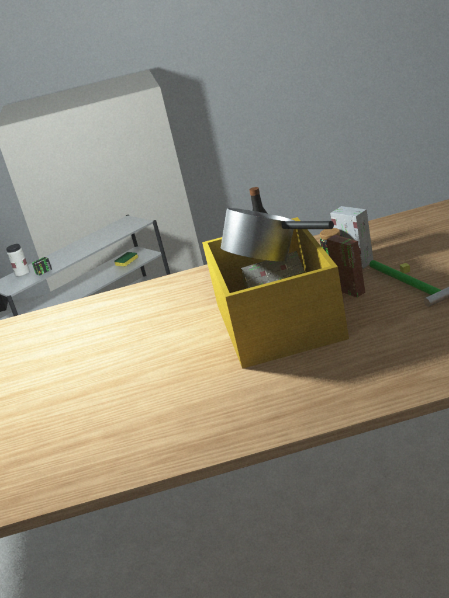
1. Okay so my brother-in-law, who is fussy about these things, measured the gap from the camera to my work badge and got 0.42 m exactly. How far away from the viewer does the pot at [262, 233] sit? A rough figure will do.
2.1 m.
